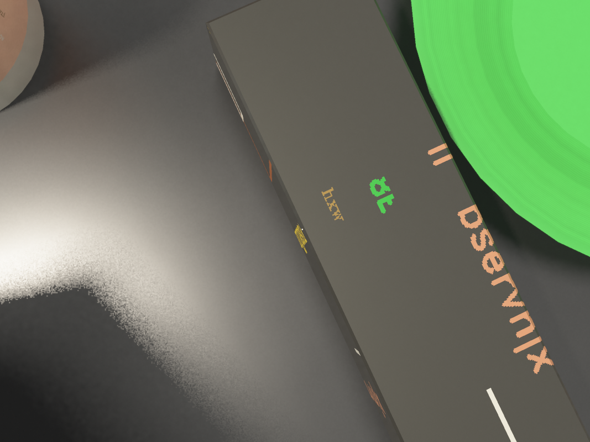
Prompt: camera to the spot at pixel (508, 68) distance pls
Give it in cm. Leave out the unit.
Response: 22

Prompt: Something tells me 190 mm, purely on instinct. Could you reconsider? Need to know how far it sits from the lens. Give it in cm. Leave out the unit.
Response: 22

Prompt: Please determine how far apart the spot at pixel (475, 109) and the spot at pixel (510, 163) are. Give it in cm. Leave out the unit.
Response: 2

